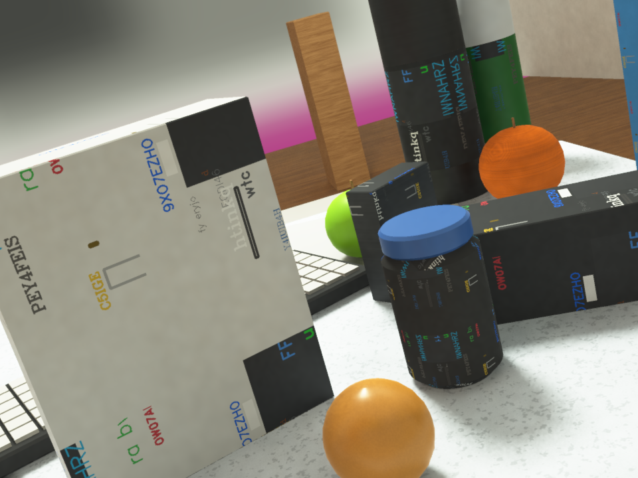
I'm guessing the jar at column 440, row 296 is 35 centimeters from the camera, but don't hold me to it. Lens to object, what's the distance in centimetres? 43.3
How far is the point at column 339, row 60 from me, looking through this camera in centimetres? 353.4
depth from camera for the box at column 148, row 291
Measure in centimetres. 41.4
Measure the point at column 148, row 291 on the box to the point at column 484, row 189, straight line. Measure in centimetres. 48.9
